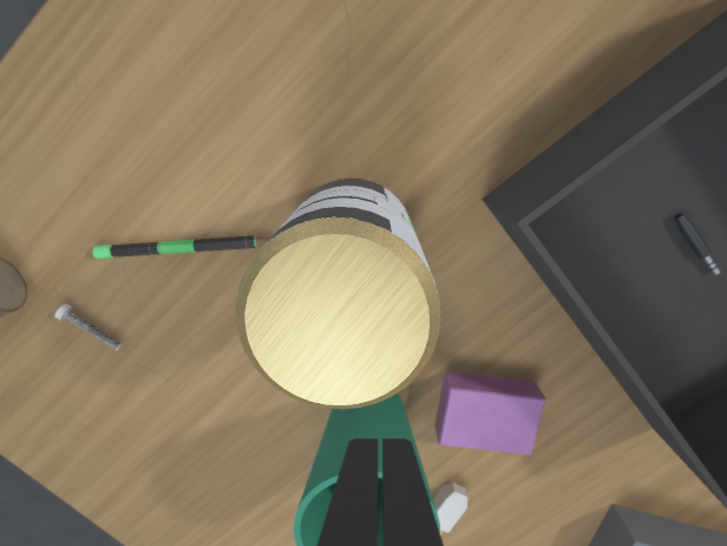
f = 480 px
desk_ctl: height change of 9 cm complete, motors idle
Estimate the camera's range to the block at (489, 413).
27.5 cm
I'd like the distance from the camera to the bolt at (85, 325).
27.9 cm
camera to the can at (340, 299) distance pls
14.8 cm
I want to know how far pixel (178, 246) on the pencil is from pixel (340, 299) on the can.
15.1 cm
